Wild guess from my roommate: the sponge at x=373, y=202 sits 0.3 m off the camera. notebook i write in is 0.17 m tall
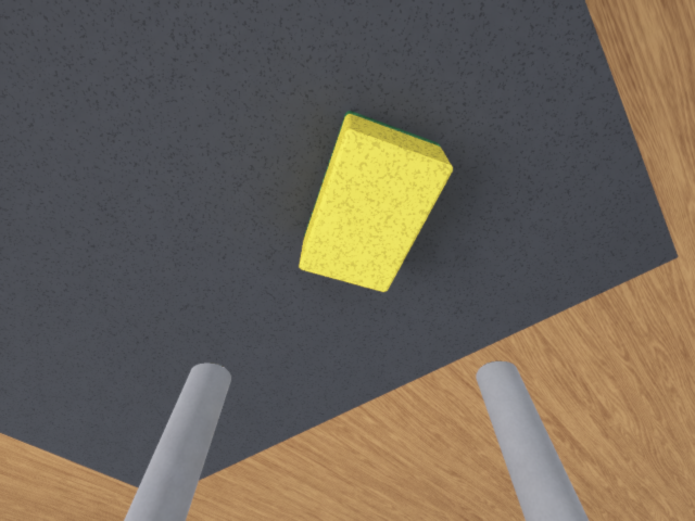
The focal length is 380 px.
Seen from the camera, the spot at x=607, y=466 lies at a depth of 2.1 m.
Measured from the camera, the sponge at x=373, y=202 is 0.22 m away.
